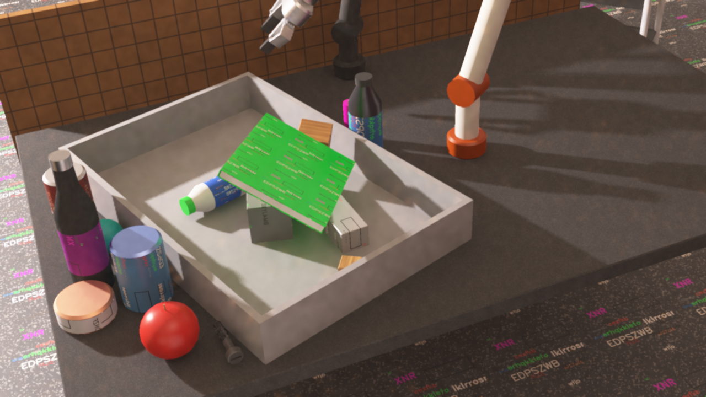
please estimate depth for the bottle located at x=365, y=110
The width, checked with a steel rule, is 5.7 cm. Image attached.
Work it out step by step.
Actual span ~ 5.7 cm (your figure)
Endpoints: (348, 111), (381, 110)
Span in the image = sqrt((381 - 348)**2 + (111 - 110)**2) = 33 px
Focal length ~ 900 px
Depth = focal length * actual span / span in the image = 900 * 5.7 / 33 = 155.5 cm
